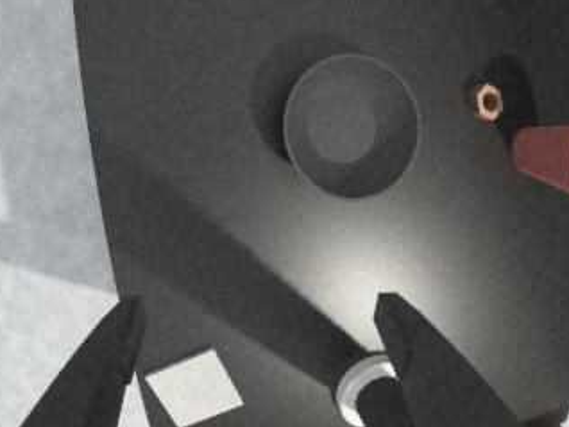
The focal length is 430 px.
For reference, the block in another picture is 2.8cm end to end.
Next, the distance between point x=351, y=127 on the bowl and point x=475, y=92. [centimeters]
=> Straight line: 14.2 centimetres.
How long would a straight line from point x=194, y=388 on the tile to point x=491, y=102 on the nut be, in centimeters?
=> Around 42.8 centimetres, point to point.
